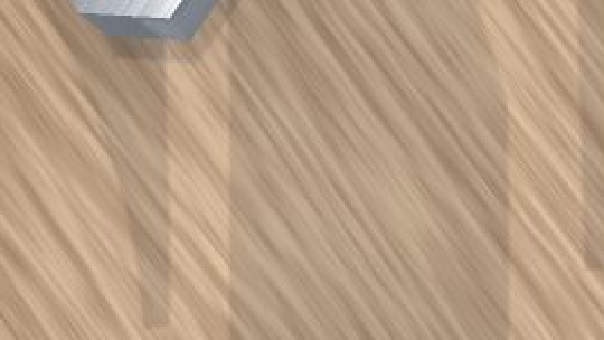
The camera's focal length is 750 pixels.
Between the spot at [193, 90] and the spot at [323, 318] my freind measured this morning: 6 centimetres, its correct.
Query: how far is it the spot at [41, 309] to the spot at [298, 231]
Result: 5.9 centimetres.
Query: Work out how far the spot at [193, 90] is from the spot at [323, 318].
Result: 6 centimetres.
